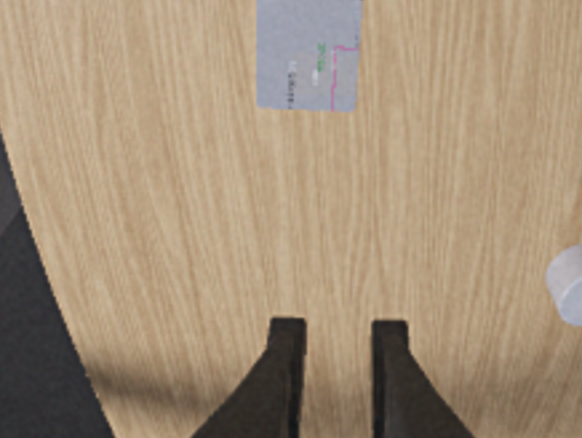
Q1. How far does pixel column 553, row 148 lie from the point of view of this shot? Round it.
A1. 33 cm.

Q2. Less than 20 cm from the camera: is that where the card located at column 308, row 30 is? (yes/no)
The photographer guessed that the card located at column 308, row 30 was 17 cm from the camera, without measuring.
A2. No.

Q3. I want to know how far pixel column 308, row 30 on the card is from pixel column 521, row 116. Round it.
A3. 13 cm.

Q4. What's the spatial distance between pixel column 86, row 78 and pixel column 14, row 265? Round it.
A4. 126 cm.

